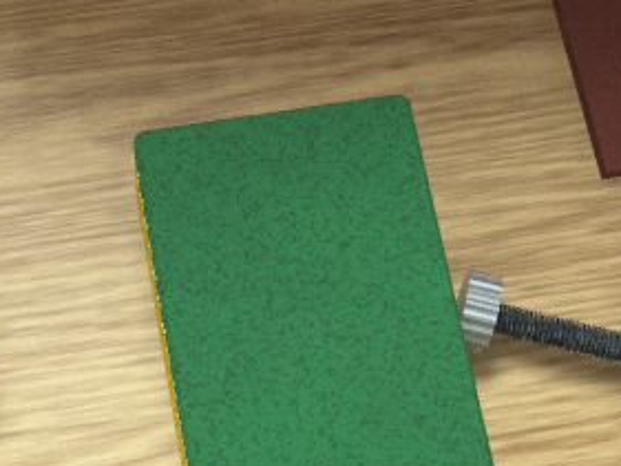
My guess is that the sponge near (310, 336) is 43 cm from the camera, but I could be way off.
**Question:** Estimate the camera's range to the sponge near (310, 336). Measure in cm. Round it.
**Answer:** 34 cm

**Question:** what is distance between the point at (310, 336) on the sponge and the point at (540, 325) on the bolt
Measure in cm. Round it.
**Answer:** 6 cm

